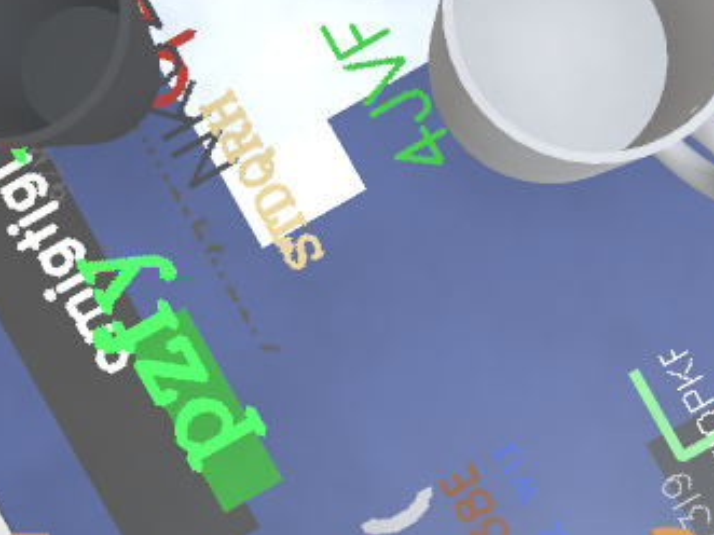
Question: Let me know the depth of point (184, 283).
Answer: 37.3 centimeters

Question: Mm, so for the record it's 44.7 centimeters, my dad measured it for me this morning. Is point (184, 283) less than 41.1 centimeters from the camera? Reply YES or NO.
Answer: NO

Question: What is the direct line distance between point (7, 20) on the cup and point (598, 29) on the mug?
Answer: 24.6 centimeters

